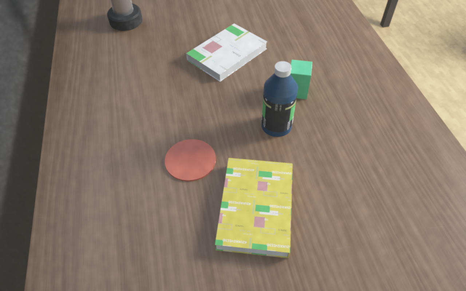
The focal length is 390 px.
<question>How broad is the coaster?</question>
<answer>0.101 m</answer>
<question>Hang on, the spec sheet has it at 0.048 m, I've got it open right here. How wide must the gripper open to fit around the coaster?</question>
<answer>0.048 m</answer>
